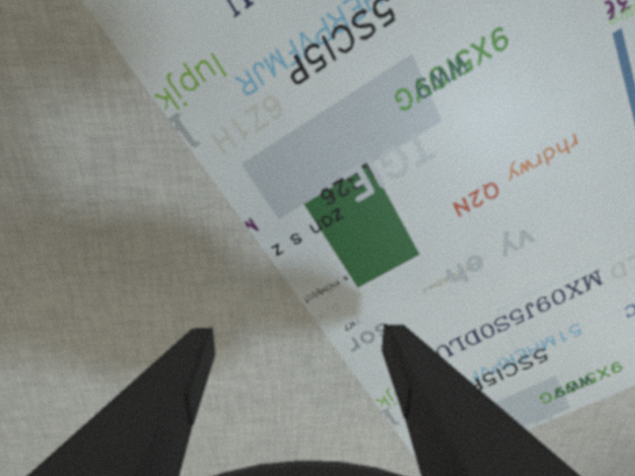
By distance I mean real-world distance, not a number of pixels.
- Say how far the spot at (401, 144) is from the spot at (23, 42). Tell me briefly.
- ~13.3 cm
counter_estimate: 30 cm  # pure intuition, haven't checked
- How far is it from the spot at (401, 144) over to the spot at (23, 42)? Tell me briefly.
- Estimated: 13.3 cm.
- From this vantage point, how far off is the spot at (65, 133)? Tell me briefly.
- Around 13.1 cm.
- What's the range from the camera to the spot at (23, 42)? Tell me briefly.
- Somewhere near 12 cm.
